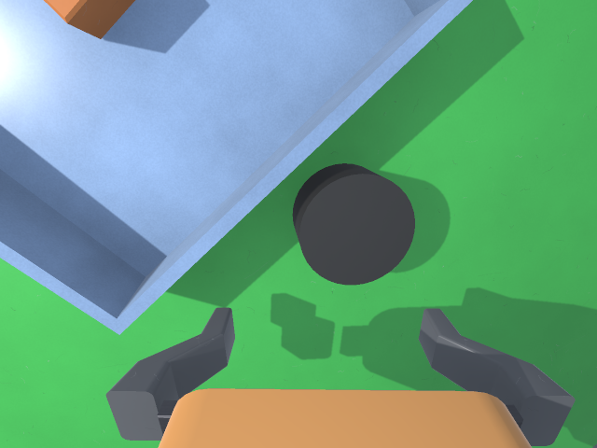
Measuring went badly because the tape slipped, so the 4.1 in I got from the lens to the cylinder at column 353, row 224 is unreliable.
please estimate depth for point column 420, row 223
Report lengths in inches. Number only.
6.8
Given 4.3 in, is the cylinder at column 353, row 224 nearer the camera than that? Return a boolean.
False
